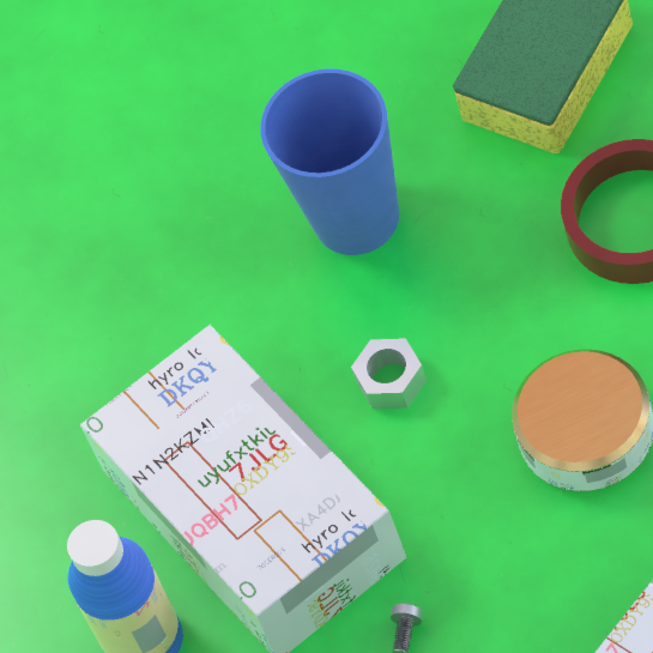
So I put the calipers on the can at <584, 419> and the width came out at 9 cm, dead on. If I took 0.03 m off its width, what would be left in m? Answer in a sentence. That would be 0.06 m.
